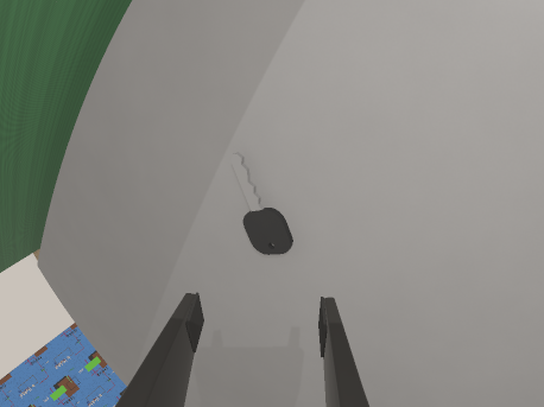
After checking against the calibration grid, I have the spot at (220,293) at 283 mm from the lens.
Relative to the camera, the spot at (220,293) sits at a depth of 283 mm.
